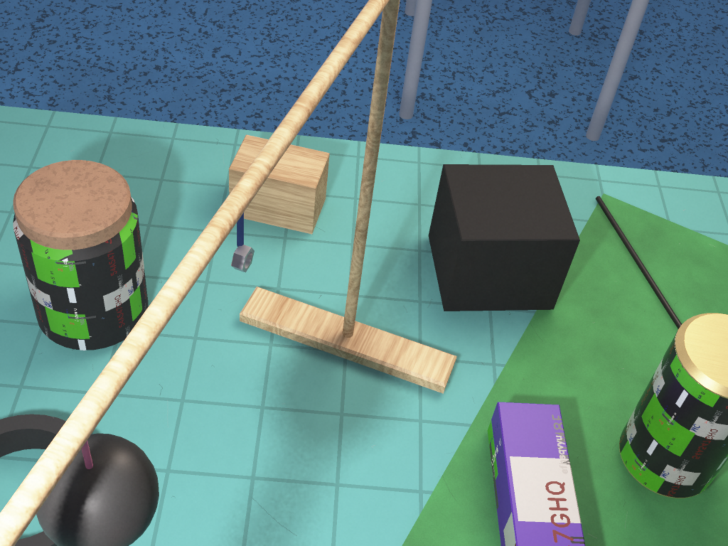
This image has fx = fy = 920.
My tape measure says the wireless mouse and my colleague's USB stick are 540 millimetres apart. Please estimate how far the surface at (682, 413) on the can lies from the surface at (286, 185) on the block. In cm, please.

34

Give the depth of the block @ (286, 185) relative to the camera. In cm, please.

72.4

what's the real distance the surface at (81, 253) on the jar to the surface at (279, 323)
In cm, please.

15.6

